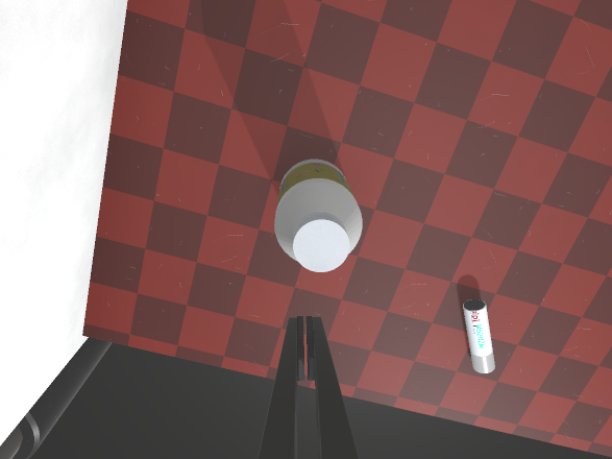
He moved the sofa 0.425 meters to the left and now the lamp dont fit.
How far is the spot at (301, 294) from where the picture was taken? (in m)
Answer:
I'd say 0.357 meters.
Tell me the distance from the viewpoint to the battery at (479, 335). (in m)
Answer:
Maybe 0.352 meters.
